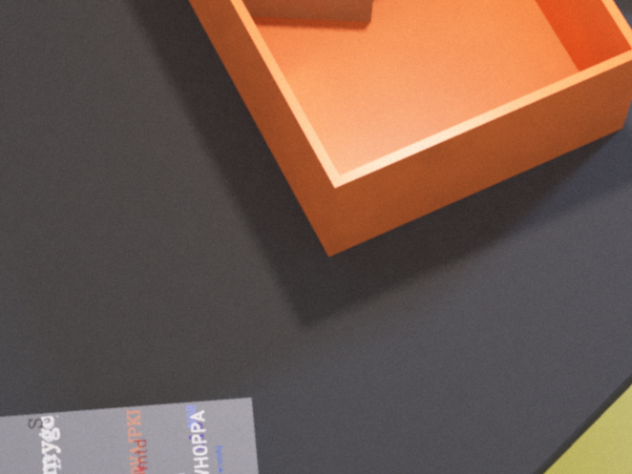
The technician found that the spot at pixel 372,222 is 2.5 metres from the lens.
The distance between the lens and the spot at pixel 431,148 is 2.4 metres.
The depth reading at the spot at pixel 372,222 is 2.5 metres.
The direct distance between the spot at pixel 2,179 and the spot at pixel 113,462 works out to 0.36 metres.
